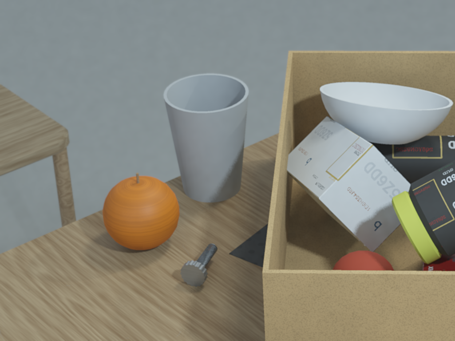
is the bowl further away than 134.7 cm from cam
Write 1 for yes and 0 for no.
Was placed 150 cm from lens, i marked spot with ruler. 1
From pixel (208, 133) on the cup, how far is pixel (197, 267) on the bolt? It comes to 18.8 cm.
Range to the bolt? That's 147.6 cm.
